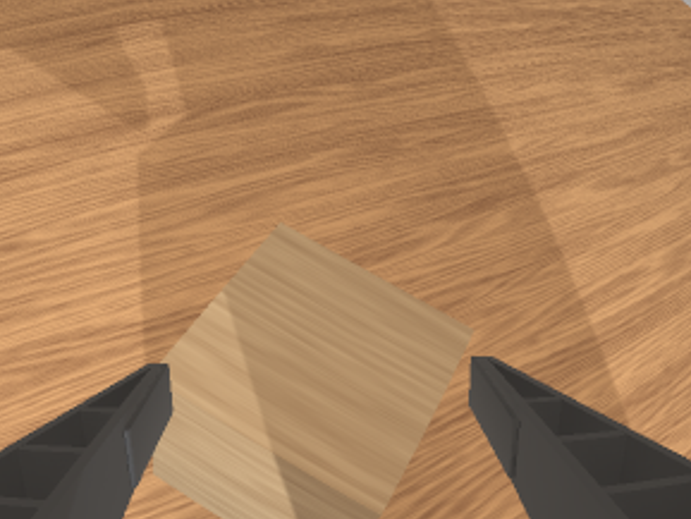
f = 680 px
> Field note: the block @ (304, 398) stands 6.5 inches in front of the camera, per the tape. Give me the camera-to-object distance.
6.5 inches
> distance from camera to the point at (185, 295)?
10.1 inches
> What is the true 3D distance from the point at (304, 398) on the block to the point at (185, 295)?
4.2 inches
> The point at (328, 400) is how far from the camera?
6.5 inches
